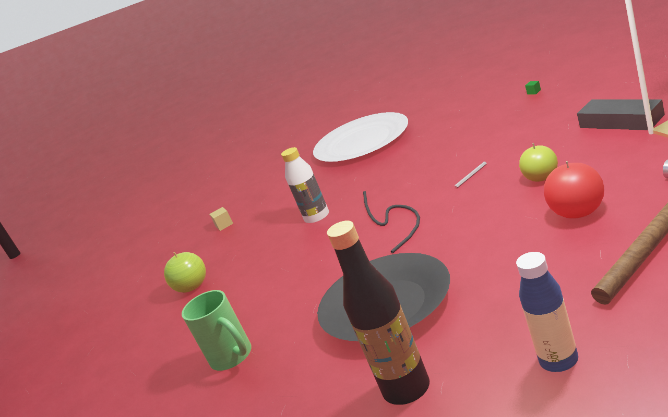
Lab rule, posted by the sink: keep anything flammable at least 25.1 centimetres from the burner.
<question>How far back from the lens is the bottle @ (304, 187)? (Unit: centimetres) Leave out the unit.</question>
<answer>129.9</answer>
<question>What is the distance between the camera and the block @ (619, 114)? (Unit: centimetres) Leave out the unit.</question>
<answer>121</answer>
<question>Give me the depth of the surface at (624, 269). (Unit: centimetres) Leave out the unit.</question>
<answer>87.5</answer>
